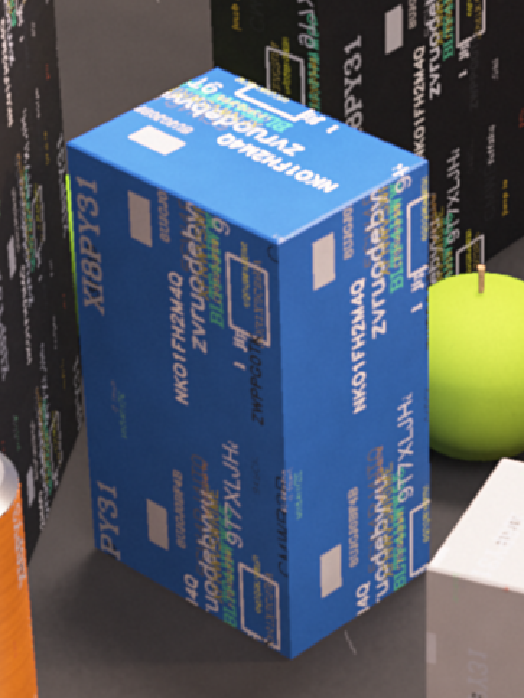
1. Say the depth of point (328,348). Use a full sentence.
Point (328,348) is at a depth of 107.6 cm.
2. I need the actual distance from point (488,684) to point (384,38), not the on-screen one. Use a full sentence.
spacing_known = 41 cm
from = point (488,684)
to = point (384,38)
Going straight from point (488,684) to point (384,38) covers 41 cm.
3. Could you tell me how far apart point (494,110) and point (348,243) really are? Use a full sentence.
The Euclidean distance from point (494,110) to point (348,243) measures 25.2 cm.
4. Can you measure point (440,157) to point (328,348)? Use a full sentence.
The direct distance between point (440,157) and point (328,348) works out to 22.4 cm.
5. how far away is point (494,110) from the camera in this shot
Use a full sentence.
The distance from the camera to point (494,110) is 129.7 cm.
